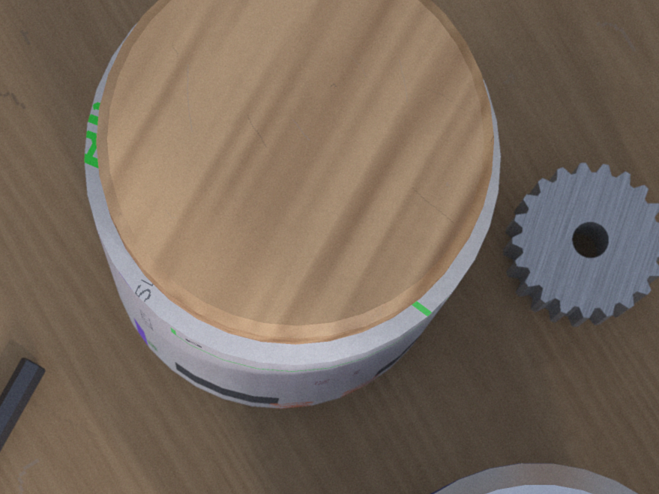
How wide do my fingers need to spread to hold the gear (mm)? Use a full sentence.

The true width of the gear is 35 millimetres.

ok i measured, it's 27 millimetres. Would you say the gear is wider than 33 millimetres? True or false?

false

